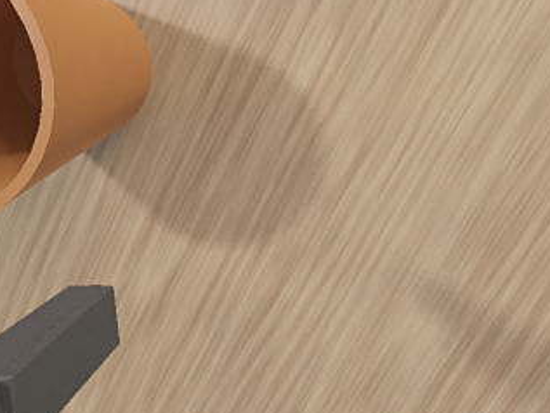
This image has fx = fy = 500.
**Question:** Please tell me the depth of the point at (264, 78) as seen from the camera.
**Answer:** ~0.203 meters

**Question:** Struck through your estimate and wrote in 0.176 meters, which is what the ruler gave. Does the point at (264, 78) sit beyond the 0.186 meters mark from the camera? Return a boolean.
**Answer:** false

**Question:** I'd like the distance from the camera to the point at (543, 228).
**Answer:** ~0.171 meters

